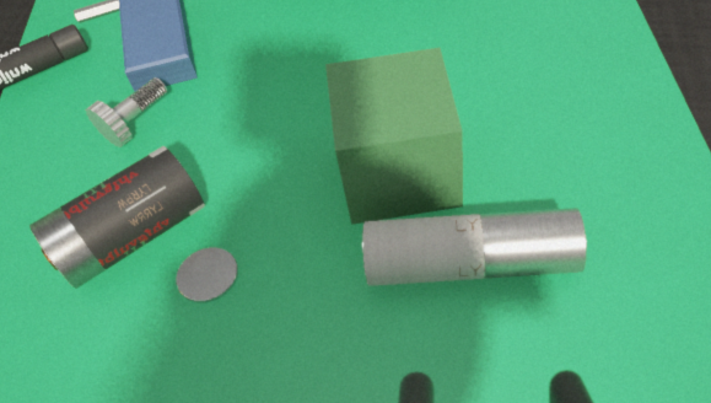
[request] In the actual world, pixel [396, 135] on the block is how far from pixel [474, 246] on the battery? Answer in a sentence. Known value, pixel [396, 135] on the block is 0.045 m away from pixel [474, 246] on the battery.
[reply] No need to estimate: it's 0.045 m.
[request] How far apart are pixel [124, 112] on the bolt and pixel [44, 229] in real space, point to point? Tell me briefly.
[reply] 0.07 m
